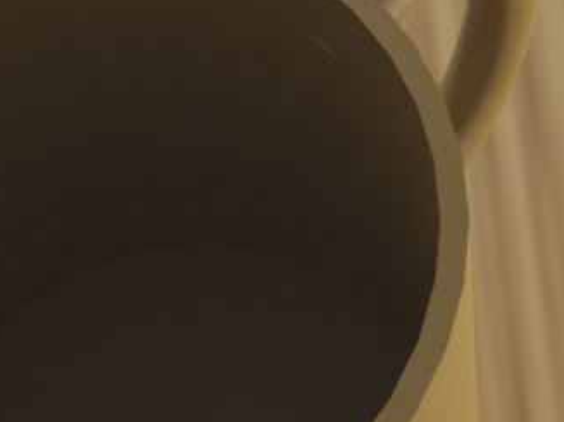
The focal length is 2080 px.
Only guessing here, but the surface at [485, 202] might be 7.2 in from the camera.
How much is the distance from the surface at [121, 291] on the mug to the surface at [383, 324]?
1.6 in
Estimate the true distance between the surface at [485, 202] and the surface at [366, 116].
3 in
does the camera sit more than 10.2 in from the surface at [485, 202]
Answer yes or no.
yes
